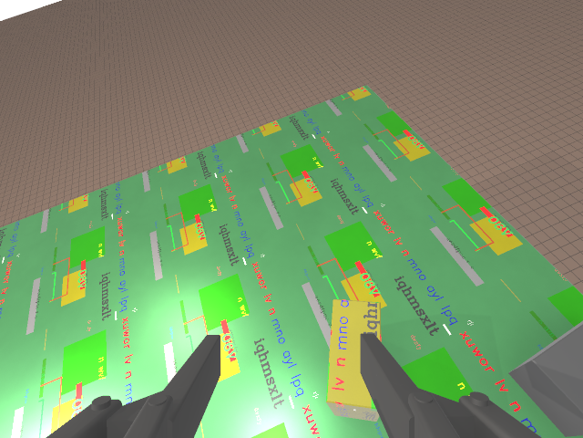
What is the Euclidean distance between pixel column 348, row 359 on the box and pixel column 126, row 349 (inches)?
9.9 inches.
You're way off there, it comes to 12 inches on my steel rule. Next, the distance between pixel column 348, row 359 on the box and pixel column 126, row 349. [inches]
12 inches.
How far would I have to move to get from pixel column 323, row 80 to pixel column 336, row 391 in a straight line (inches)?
84.1 inches.
